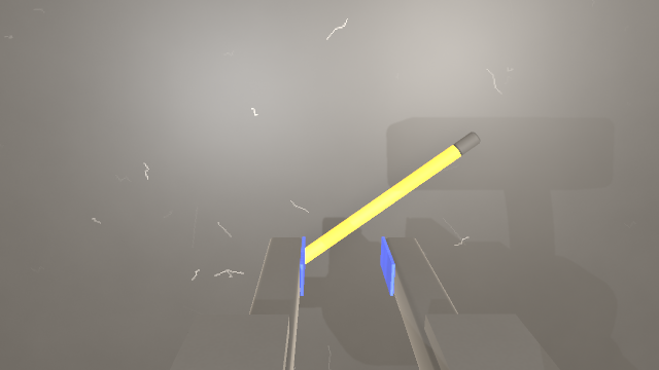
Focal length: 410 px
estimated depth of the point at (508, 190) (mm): 243
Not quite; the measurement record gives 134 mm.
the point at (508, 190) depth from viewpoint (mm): 134
